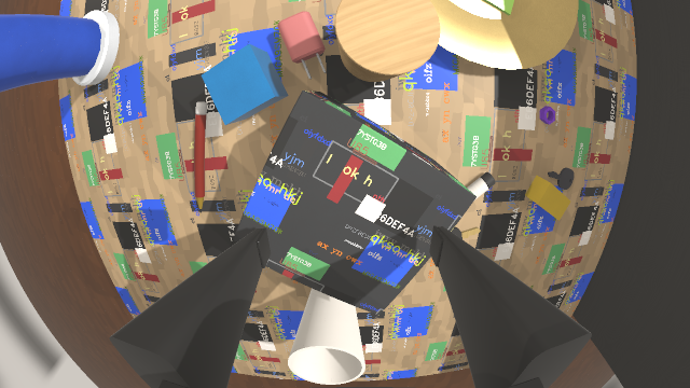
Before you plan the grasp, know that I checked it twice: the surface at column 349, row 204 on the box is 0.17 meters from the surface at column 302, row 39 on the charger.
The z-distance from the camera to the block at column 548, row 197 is 0.281 meters.
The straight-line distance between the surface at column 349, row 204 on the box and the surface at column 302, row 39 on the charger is 0.17 meters.
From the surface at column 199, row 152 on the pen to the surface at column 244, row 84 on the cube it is 0.117 meters.
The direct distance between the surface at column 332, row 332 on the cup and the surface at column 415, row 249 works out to 0.132 meters.
